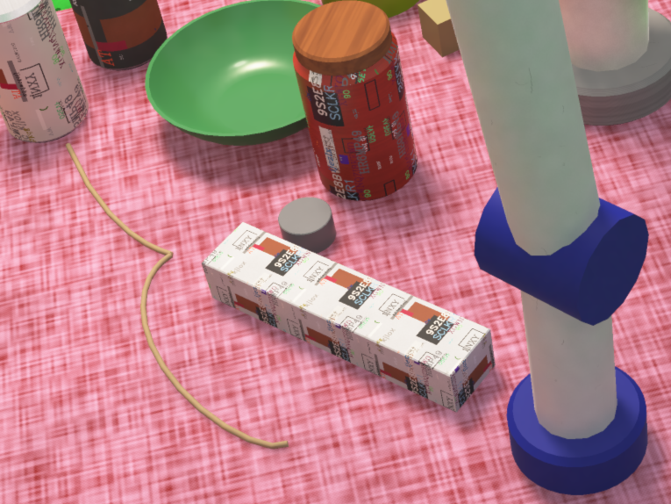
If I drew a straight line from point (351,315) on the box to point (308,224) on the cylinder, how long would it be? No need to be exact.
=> 0.11m
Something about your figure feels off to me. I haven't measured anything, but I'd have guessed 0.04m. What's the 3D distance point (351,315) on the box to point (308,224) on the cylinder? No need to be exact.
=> 0.11m
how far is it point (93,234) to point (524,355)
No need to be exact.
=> 0.34m
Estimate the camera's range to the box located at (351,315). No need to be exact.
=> 1.01m
